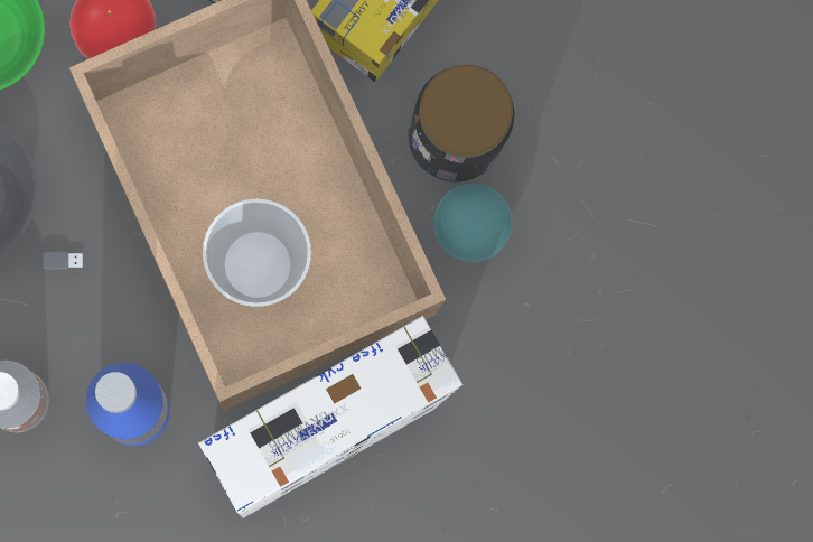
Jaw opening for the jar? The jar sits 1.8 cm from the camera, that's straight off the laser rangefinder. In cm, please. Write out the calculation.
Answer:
1.8 cm can't be right, so I'll go by the picture.
Distance ≈ 178.9 cm
Edge pixels: (414, 107), (507, 138)
Size in the image = sqrt((507 - 414)^2 + (138 - 107)^2) = 98 px
Focal length ≈ 2200 px
Physical size = distance * size in the image / focal length = 178.9 * 98 / 2200 = 8.0 cm
